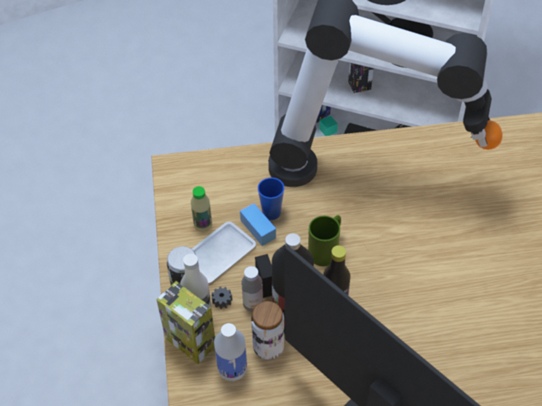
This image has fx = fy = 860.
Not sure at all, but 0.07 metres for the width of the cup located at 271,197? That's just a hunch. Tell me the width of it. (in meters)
About 0.06 metres.
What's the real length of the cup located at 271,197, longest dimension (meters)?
About 0.1 metres.
